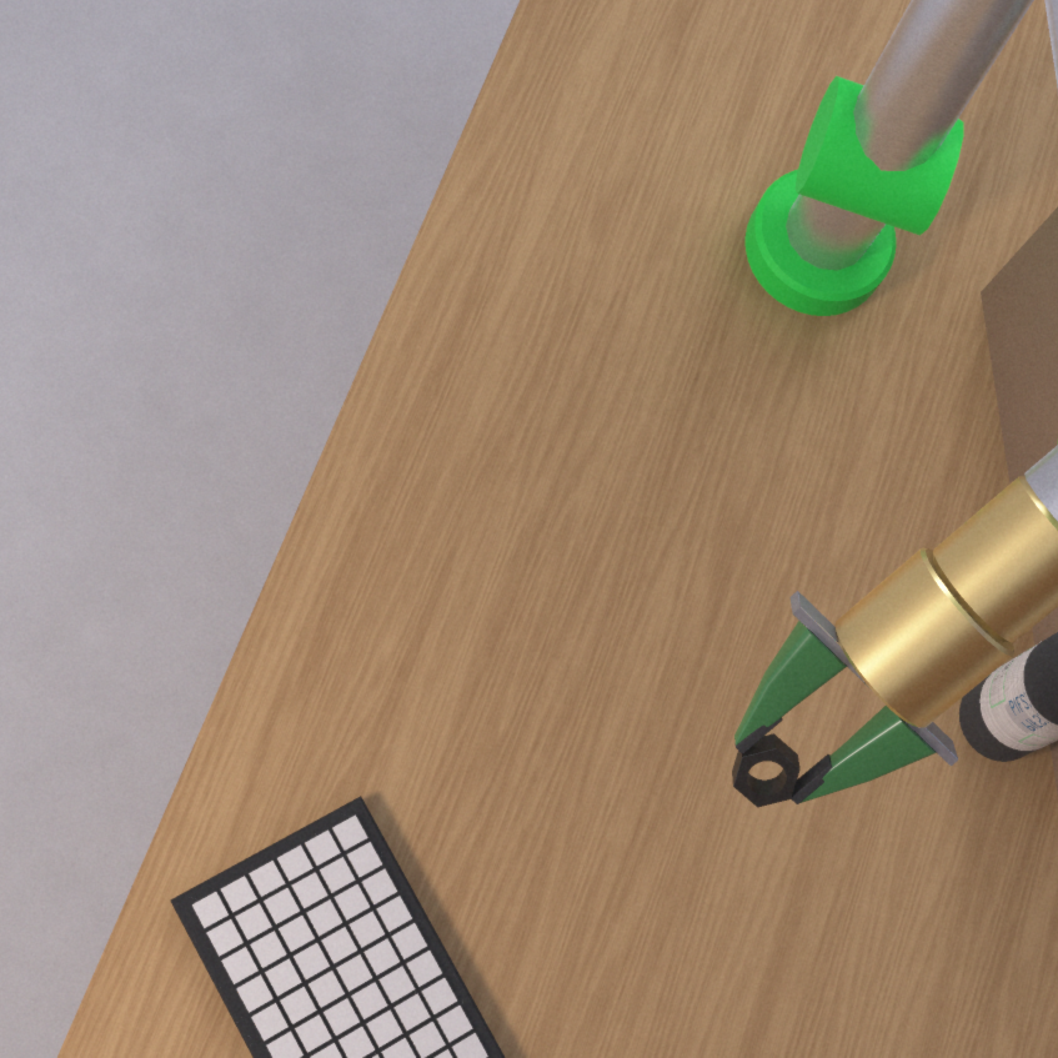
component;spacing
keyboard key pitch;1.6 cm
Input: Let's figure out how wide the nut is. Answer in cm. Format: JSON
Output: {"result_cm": 3.5}
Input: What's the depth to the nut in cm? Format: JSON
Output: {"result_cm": 106.6}
